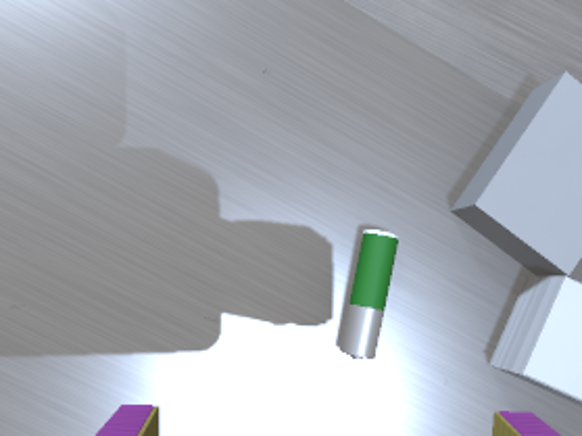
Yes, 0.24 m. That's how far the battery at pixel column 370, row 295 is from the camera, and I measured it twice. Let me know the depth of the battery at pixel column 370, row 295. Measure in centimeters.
24

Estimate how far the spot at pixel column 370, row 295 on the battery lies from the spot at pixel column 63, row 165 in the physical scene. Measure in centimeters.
12.6

